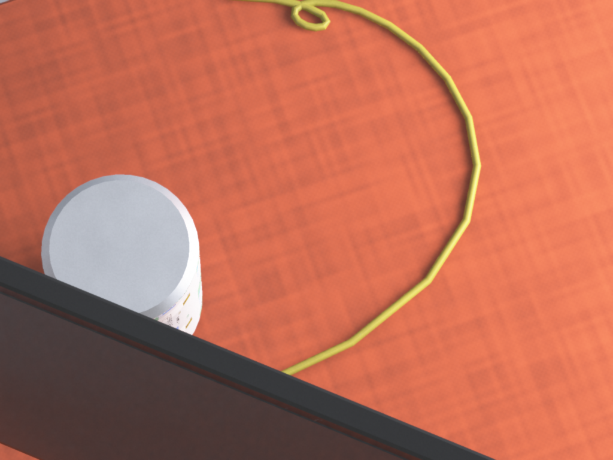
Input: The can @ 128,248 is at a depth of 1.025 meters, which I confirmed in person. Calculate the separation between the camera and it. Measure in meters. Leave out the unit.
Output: 1.025
